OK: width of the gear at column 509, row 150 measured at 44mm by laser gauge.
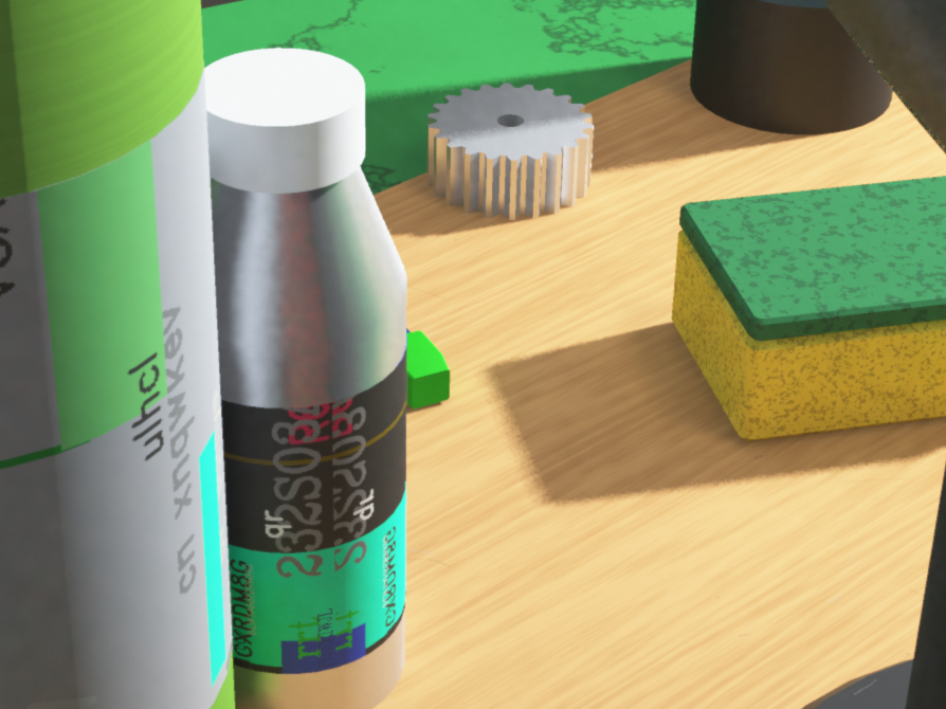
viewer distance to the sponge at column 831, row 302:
516mm
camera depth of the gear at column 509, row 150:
609mm
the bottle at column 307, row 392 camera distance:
405mm
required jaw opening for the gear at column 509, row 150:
44mm
